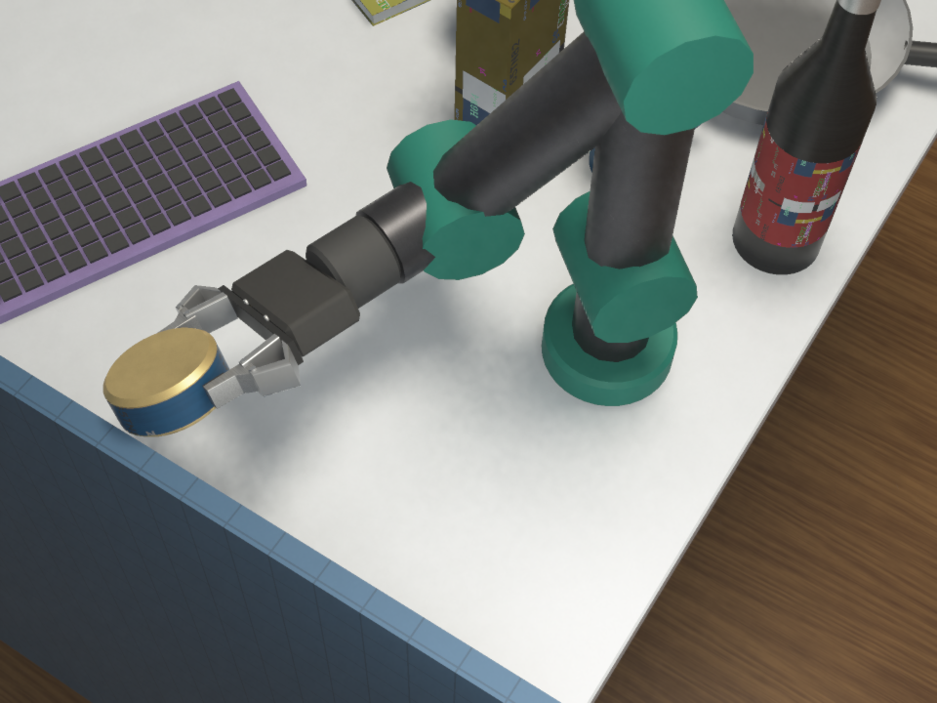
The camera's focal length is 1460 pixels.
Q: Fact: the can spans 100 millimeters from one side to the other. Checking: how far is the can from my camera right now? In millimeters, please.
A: The camera is 1204 millimeters from the can.
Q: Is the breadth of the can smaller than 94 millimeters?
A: No
